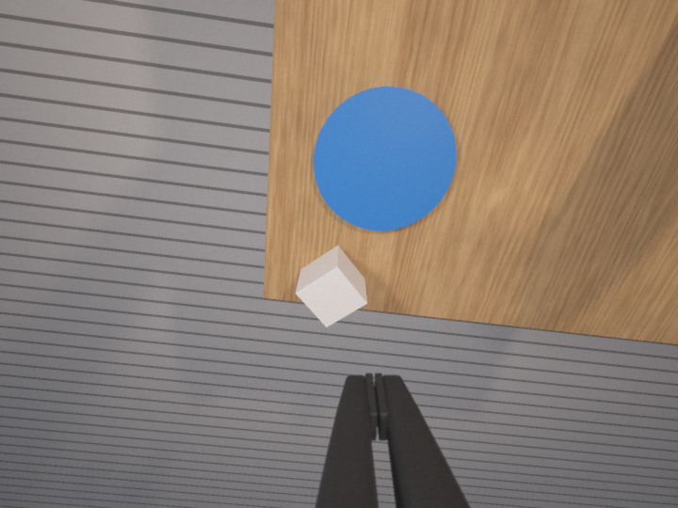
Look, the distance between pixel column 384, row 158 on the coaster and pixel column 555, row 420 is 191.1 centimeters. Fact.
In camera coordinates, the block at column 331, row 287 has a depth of 30.5 centimeters.
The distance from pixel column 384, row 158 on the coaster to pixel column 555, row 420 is 191.1 centimeters.
